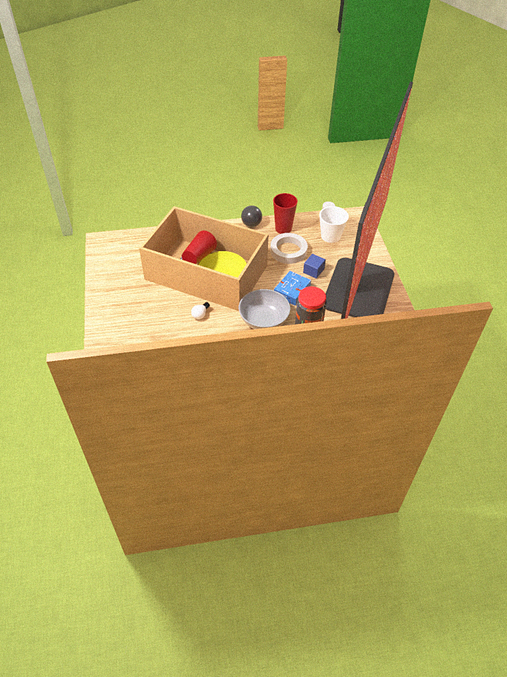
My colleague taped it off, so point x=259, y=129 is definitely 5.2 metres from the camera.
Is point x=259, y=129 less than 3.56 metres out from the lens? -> No
